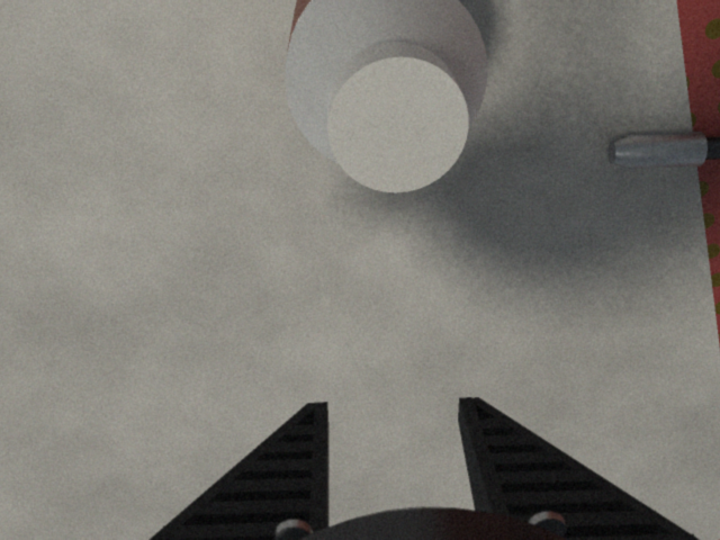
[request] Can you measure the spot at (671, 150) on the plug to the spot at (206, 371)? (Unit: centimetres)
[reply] about 21.2 centimetres
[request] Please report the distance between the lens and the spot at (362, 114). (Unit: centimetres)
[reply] about 15.7 centimetres
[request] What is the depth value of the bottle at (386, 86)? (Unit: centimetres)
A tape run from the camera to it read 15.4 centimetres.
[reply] 15.4 centimetres
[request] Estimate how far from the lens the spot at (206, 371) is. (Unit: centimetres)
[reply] about 33.4 centimetres
